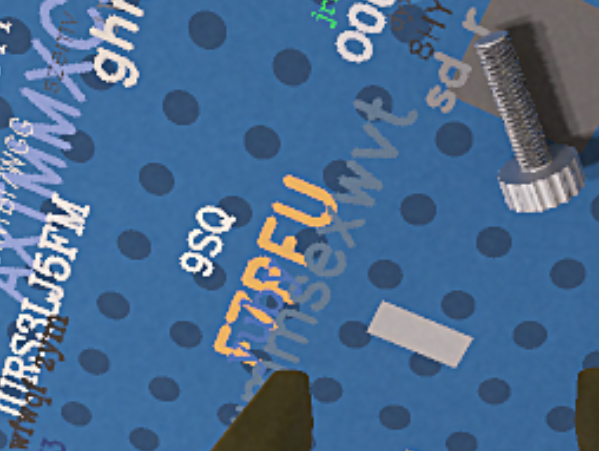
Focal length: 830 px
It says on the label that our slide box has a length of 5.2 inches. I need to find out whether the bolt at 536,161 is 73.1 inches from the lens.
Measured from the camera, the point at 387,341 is 8.9 inches away.
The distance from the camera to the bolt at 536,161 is 7.1 inches.
